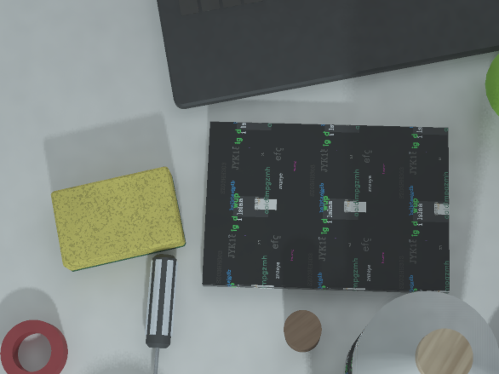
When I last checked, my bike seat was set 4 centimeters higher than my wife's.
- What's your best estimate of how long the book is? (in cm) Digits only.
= 20.3
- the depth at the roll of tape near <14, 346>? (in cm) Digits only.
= 89.4
